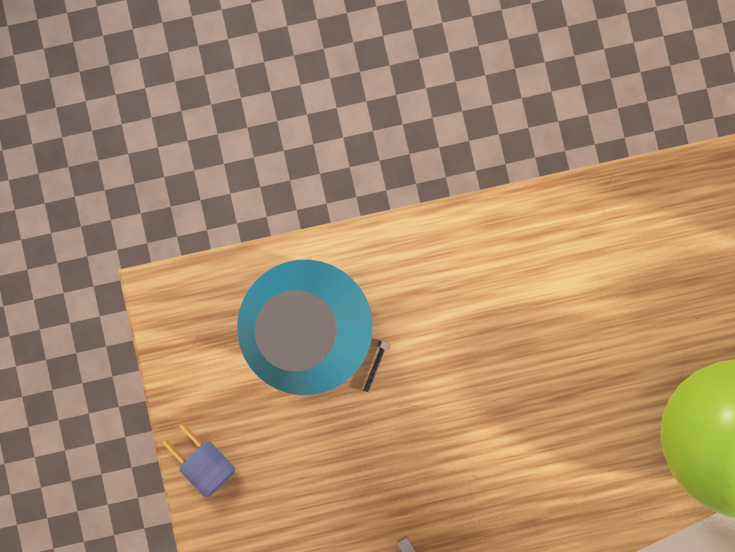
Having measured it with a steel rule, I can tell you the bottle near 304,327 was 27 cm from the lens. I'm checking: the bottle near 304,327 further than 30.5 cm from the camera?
Nope
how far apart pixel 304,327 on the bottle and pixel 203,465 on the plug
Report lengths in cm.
It comes to 14.9 cm.
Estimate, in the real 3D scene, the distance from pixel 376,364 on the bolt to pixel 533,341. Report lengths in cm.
It comes to 7.6 cm.
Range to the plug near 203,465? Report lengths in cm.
The depth is 38.9 cm.
